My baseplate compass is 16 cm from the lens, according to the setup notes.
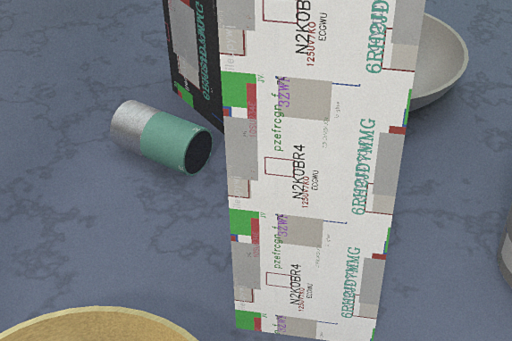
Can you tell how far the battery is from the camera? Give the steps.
Real size ≈ 6.8 cm
Edges: (113, 118), (209, 156)
Size in the image = √((209 - 113)² + (156 - 118)²) = 103 px
Focal length ≈ 700 px
Depth = focal length × real size / size in the image = 700 × 6.8 / 103 = 46.2 cm
